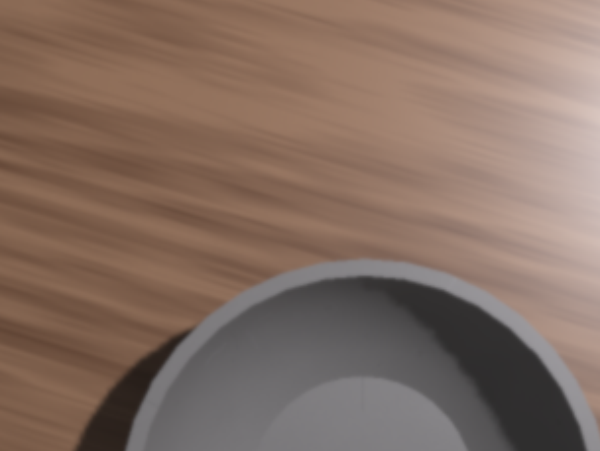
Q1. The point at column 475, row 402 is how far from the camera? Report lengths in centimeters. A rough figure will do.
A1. 25 centimetres.

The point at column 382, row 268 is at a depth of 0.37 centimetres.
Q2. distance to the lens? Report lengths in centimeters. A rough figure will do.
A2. About 23 centimetres, going by the photo. Is 0.37 centimetres a typo?

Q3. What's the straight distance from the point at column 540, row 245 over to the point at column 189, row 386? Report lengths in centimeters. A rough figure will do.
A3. 8 centimetres.

